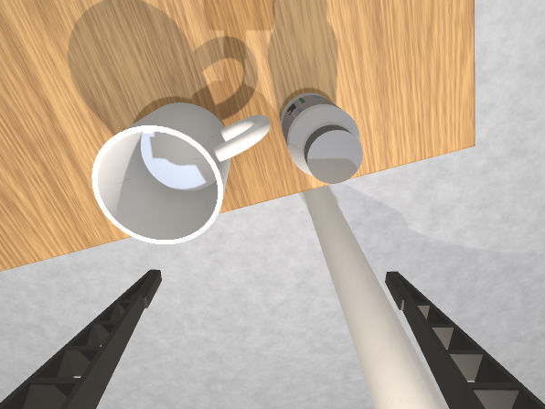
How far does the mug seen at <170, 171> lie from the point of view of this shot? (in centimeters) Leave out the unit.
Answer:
27.2
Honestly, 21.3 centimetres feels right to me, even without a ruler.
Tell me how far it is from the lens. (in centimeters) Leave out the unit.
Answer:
27.2
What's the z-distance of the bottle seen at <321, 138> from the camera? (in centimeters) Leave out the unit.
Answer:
17.2
